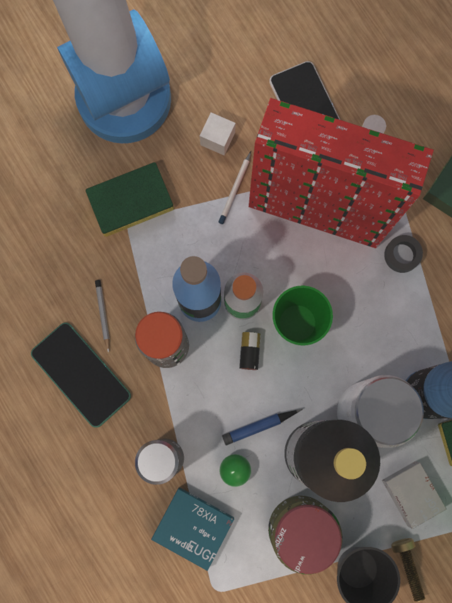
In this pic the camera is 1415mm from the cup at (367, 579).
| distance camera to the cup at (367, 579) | 1415mm |
